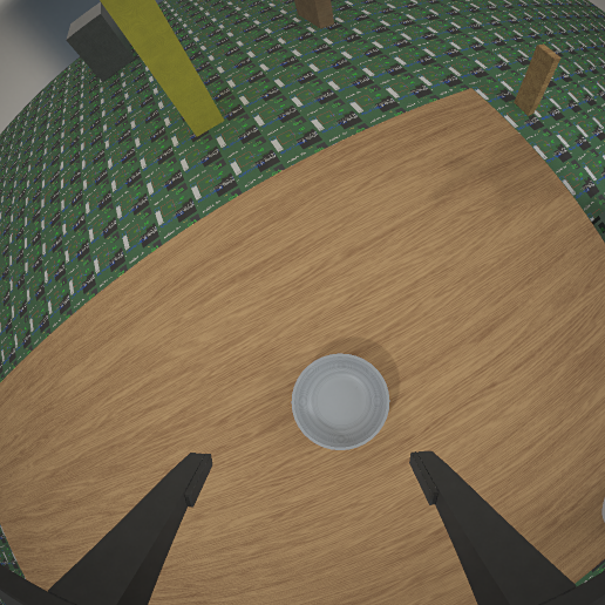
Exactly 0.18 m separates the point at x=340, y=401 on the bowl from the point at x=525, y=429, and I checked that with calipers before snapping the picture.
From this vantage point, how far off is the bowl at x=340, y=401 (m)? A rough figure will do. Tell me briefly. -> Depth: 0.27 m.
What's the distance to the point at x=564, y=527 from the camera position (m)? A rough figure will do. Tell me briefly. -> 0.2 m from the camera.
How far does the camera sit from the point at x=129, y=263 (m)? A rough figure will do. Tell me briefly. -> 1.21 m.
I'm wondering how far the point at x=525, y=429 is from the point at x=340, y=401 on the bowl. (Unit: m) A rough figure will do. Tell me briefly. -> 0.18 m
